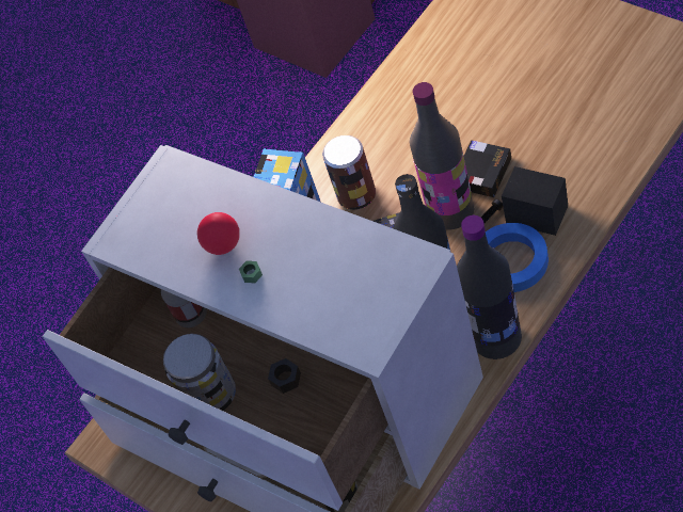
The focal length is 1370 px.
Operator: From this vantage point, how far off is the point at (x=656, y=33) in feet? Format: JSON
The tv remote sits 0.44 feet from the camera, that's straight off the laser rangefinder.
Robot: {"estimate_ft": 7.6}
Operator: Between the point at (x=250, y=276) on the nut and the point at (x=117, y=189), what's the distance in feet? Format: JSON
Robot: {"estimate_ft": 5.1}
